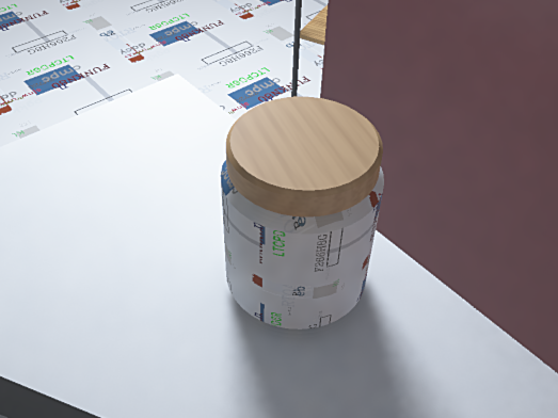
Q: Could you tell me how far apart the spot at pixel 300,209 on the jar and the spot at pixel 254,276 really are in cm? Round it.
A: 5 centimeters
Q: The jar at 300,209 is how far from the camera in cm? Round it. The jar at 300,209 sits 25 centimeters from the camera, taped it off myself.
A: The camera is 25 centimeters from the jar at 300,209.
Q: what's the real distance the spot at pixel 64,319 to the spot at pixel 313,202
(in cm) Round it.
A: I get 15 centimeters.
